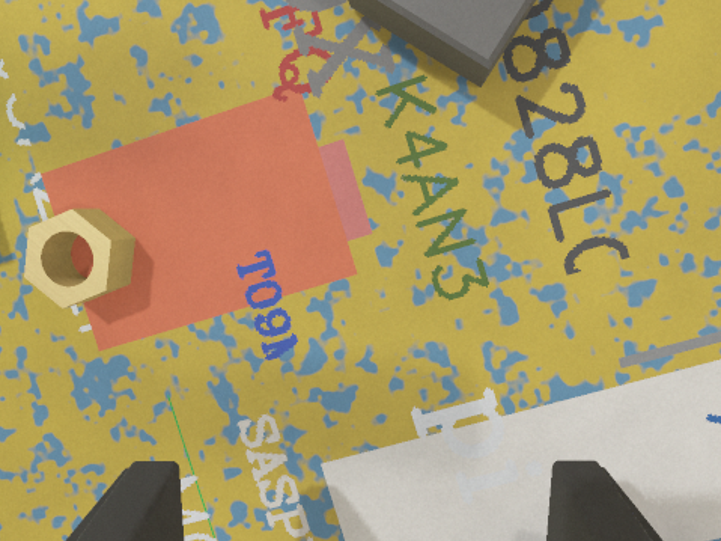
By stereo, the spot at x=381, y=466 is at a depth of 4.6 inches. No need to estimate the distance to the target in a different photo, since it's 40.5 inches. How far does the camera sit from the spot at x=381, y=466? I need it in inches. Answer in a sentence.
I'll go with the given 4.6 inches.
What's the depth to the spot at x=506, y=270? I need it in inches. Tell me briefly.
4.3 inches from the camera.
